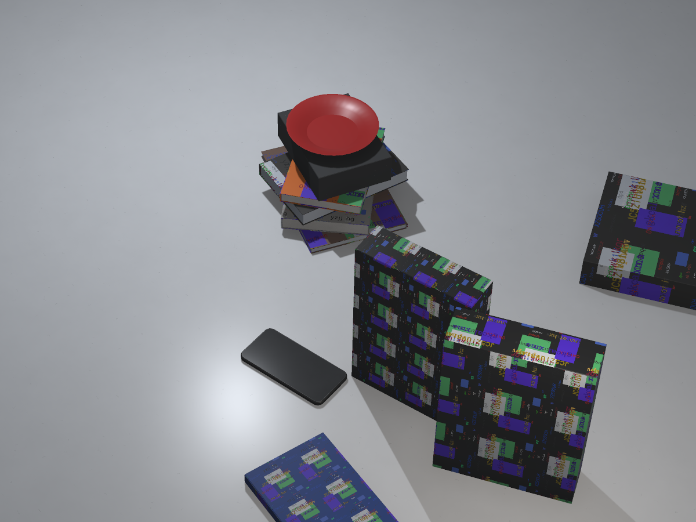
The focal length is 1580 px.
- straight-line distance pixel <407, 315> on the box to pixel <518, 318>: 1 foot
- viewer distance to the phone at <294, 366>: 7 feet
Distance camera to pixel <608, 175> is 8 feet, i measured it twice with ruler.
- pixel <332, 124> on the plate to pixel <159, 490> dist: 2 feet
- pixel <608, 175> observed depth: 8 feet
